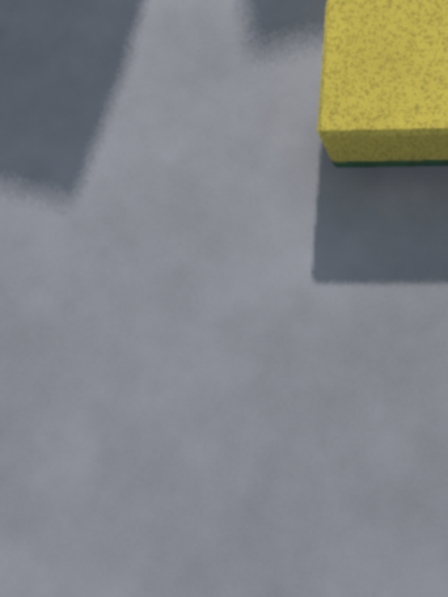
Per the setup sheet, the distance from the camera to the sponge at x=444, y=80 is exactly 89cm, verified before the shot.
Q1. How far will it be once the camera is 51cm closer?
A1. That would be 38cm.

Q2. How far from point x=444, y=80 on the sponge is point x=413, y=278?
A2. Straight line: 9cm.

